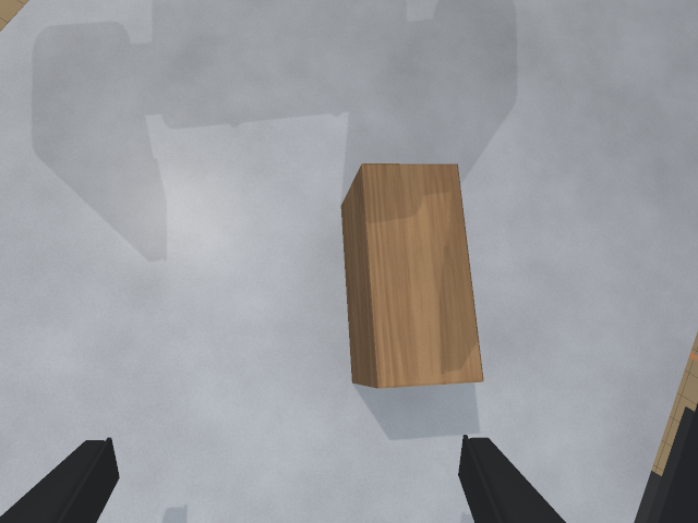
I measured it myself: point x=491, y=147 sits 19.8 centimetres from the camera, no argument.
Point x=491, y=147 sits 19.8 centimetres from the camera.
